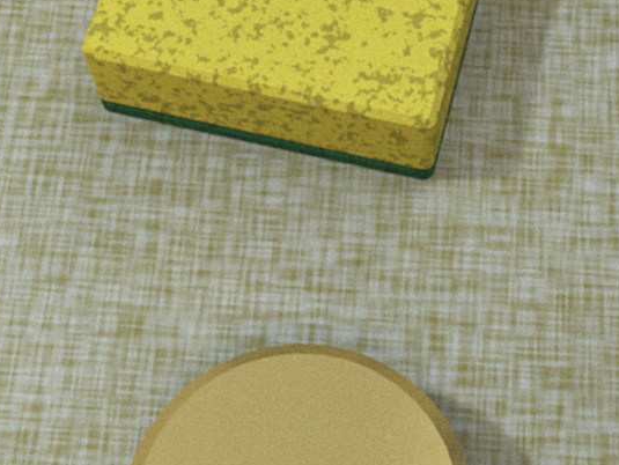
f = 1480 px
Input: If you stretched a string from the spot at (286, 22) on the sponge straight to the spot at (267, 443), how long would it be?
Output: 11.9 cm
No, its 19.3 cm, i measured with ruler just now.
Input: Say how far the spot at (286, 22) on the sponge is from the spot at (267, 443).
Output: 19.3 cm
